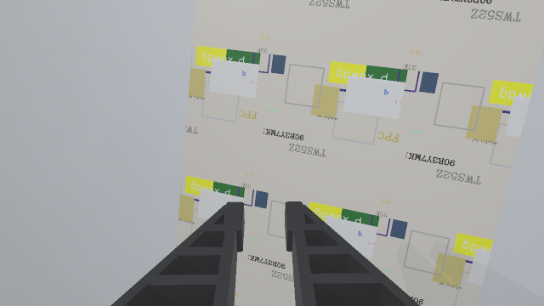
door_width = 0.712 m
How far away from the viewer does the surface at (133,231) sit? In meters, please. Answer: Roughly 0.304 m.
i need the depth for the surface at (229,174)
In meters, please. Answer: The camera is 0.272 m from the surface at (229,174).
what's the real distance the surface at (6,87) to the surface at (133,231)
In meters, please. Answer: ~0.161 m
